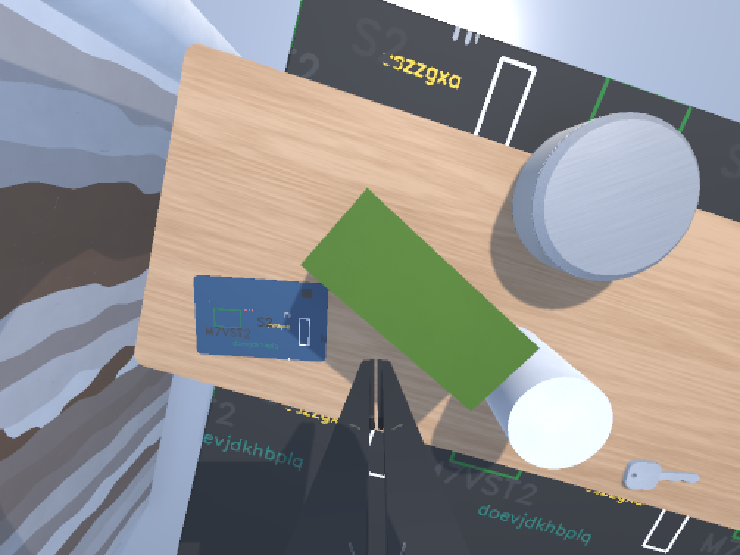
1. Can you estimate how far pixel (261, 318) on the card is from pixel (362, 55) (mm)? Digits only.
168
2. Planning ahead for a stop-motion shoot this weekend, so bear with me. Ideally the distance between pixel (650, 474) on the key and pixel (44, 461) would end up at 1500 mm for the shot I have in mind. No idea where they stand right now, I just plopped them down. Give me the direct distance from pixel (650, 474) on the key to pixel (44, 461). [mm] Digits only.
821
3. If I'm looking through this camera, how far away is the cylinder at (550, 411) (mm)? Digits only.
168
